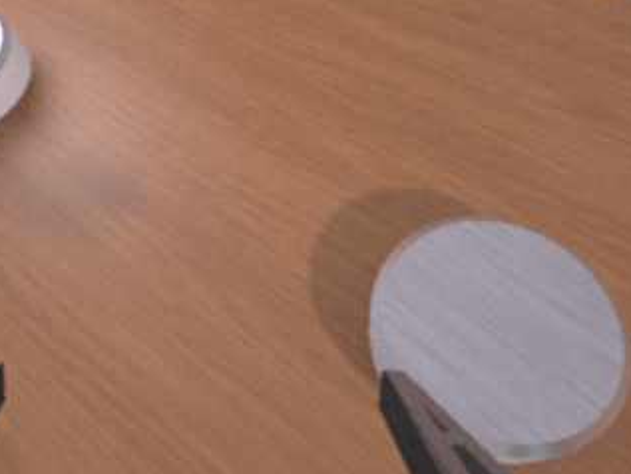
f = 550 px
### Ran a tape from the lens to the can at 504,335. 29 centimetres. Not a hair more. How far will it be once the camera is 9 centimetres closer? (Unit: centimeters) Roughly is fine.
20

